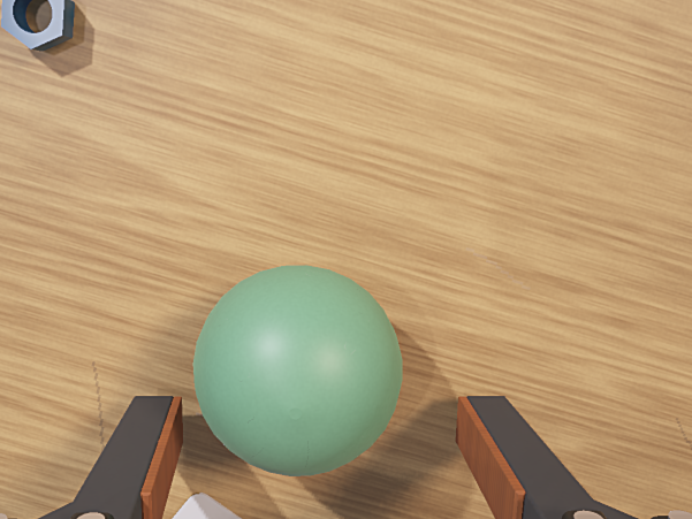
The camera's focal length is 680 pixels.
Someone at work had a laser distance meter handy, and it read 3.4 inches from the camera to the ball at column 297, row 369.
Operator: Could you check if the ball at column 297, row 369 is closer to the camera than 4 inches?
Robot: yes
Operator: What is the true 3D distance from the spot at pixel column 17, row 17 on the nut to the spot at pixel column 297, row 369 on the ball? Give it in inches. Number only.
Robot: 2.7
